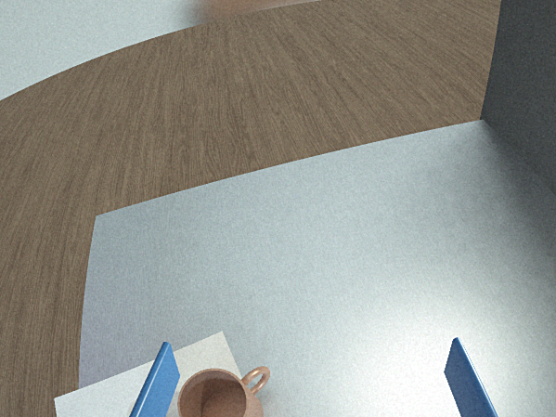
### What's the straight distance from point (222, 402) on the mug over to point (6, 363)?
Roughly 156.5 cm in a straight line.

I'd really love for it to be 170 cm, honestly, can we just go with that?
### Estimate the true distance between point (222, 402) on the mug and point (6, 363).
Close to 156.5 cm.

